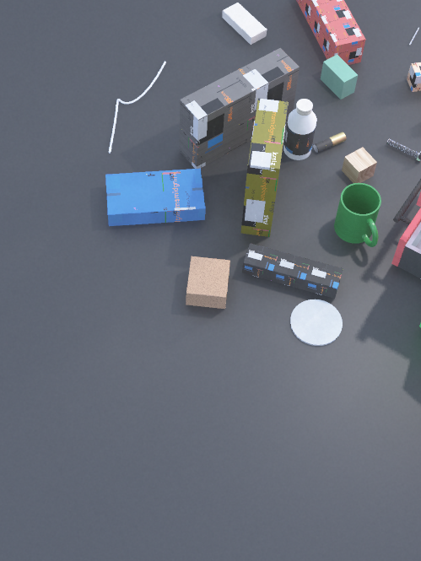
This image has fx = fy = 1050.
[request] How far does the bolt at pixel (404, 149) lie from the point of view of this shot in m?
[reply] The bolt at pixel (404, 149) sits about 2.03 m away.
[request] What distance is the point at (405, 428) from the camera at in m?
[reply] Roughly 1.75 m from the viewpoint.
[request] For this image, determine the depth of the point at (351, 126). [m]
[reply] Looks like 2.08 m.
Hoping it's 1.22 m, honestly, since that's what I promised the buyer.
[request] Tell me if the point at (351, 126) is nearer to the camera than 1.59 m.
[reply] no
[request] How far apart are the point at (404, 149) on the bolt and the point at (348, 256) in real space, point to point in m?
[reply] Roughly 0.27 m.
